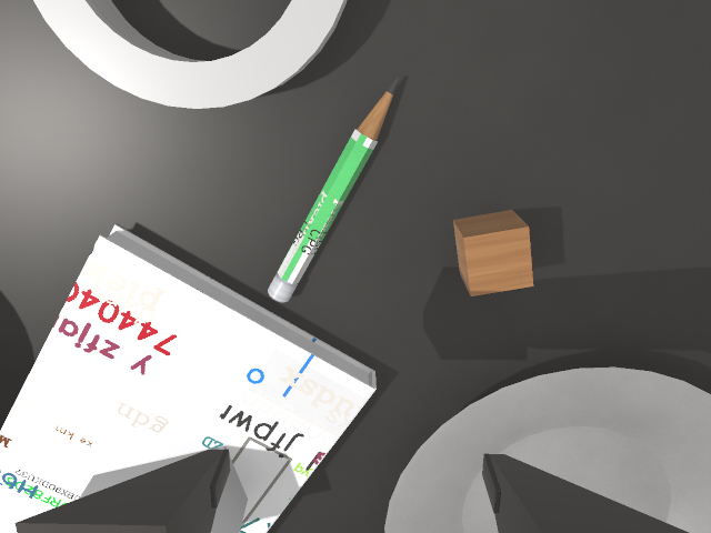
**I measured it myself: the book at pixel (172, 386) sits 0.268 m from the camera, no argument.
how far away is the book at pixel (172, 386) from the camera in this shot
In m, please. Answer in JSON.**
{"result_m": 0.268}

